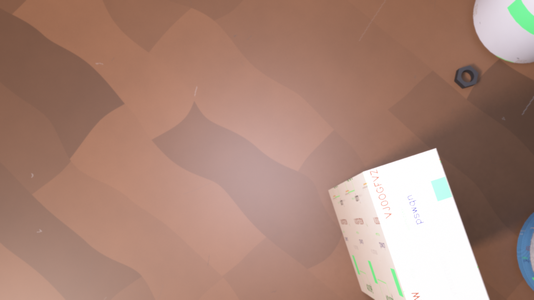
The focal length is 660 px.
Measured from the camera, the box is 13.7 inches away.
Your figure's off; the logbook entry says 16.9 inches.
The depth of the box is 16.9 inches.
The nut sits 26.5 inches from the camera.
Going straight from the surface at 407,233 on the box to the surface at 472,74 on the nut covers 11.8 inches.
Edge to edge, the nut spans 0.9 inches.
